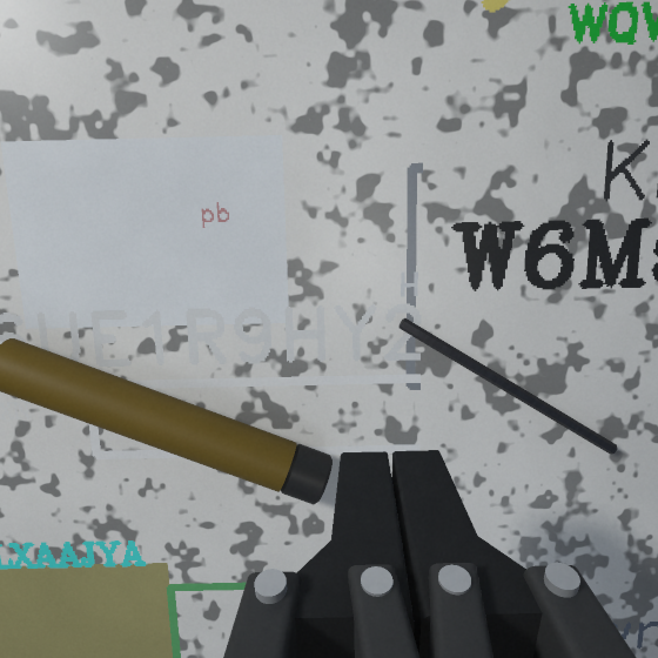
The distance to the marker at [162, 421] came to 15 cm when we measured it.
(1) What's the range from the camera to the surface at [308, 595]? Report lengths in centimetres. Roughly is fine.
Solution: 7
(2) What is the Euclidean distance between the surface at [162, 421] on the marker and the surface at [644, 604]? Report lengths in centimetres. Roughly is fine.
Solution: 18
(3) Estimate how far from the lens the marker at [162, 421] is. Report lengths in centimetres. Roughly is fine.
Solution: 15
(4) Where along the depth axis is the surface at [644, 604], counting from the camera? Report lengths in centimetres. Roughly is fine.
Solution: 18
